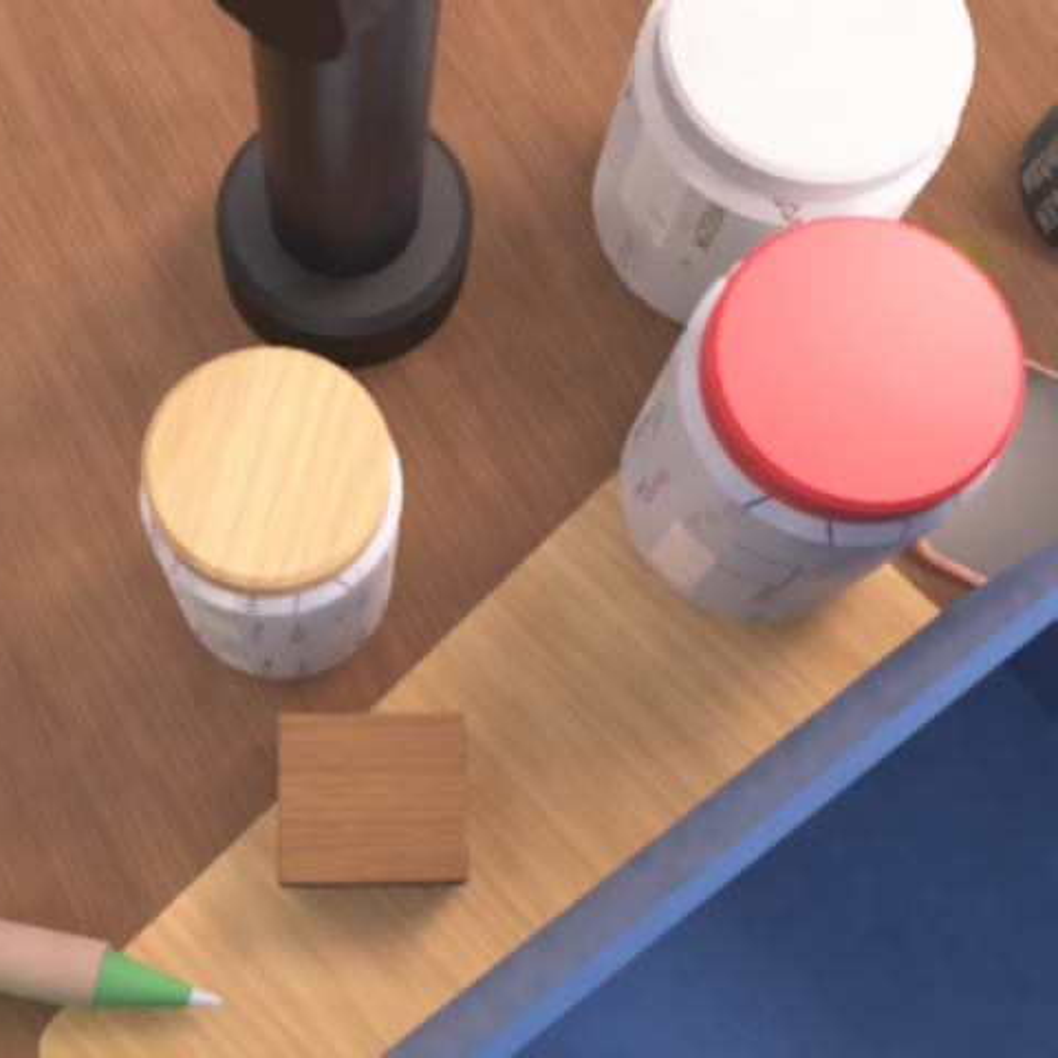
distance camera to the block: 0.427 meters
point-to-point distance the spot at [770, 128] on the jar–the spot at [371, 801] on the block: 0.201 meters
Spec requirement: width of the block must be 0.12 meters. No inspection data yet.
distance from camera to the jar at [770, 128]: 0.403 meters
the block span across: 0.05 meters
